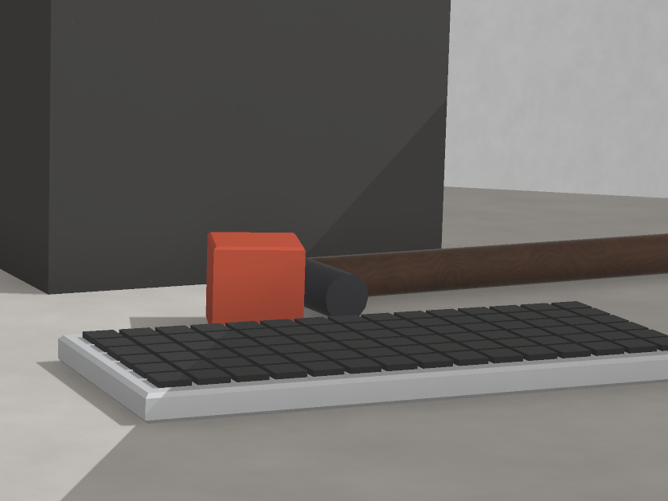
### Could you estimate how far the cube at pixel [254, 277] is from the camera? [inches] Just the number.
46.2

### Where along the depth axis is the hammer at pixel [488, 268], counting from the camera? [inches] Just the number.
52

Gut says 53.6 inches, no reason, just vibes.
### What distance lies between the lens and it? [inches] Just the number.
52

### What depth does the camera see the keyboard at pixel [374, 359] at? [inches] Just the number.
41.8

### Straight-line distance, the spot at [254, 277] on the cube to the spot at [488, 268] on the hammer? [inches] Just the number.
7.8

